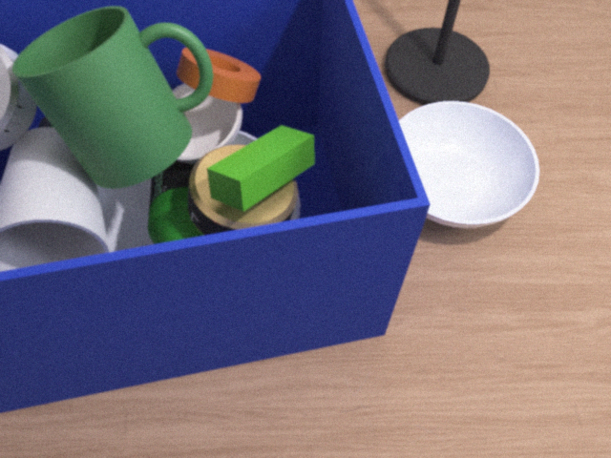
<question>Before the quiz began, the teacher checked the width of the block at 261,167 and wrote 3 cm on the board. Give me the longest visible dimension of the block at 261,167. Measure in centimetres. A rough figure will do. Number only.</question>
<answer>7</answer>
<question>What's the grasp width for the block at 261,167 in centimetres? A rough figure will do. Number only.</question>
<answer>3</answer>
